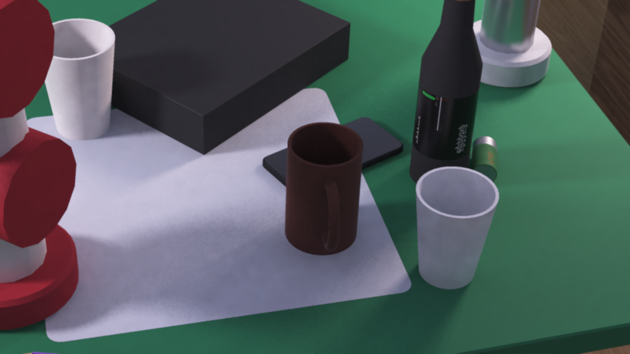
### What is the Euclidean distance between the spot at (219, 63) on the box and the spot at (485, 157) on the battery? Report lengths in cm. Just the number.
30.7

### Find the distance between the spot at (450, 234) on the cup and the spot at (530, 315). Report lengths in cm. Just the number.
11

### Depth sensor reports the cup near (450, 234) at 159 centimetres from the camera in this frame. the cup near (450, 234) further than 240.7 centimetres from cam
No

